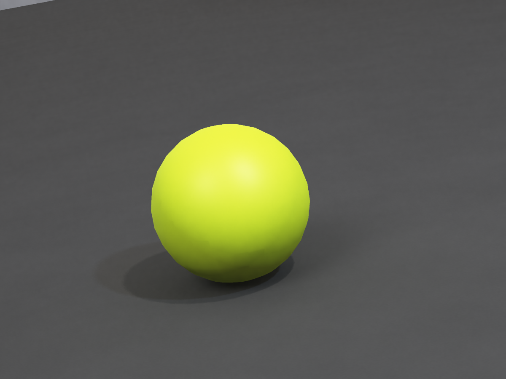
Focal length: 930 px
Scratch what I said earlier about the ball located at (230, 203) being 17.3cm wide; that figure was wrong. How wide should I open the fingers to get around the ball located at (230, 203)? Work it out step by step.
Depth ≈ 37.9 cm
Endpoints: (151, 203), (309, 203)
Apparent span = 309 - 151 = 158 px
Physical span = depth · apparent span / focal length = 37.9 · 158 / 930 = 6.4 cm
